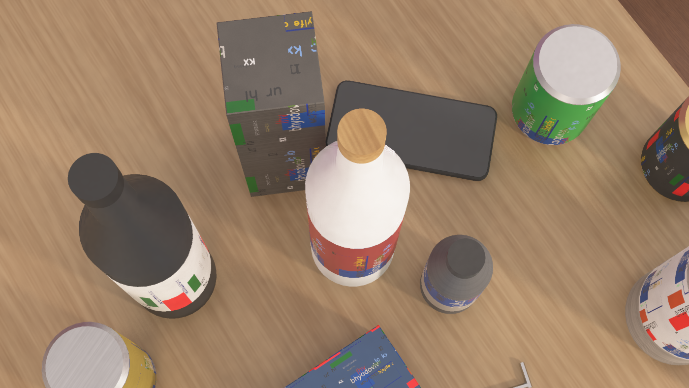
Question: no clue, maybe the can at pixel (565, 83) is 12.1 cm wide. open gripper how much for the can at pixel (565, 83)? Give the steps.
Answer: Distance from the camera ~ 80.7 cm
Edge pixels: (530, 59), (598, 109)
Size in pixels = sqrt((598 - 530)**2 + (109 - 59)**2) = 84 px
Focal length ~ 950 px
Actual size = distance from the camera * size in pixels / focal length = 80.7 * 84 / 950 = 7.1 cm
